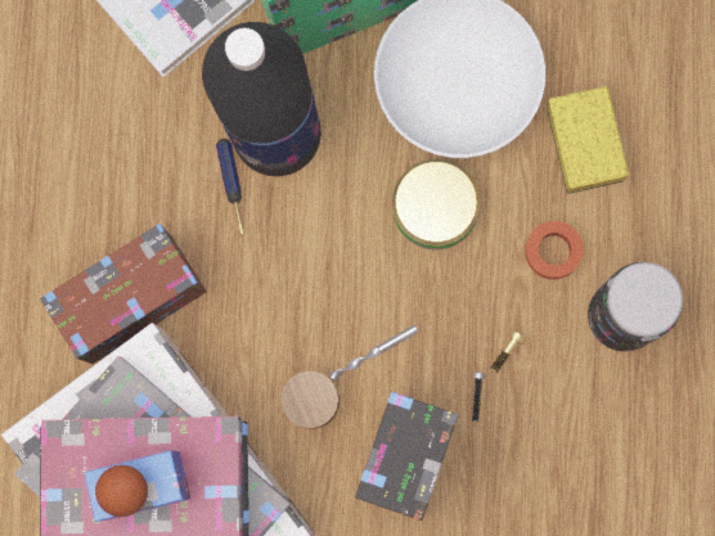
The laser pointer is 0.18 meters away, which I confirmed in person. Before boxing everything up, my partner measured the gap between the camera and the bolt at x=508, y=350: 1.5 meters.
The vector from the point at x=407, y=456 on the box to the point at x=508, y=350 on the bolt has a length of 0.21 meters.
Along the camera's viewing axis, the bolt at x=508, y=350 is 1.5 meters out.
